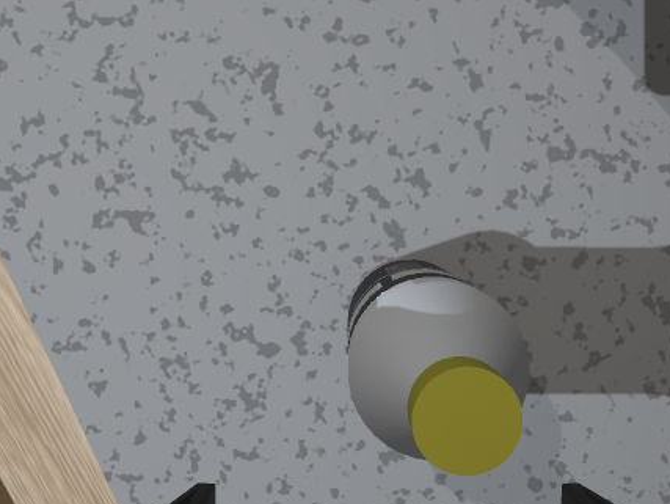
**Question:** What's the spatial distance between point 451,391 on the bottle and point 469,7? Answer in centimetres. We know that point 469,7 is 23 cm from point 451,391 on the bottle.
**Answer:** 23 cm.

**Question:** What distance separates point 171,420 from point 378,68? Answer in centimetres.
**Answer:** ~20.7 cm.

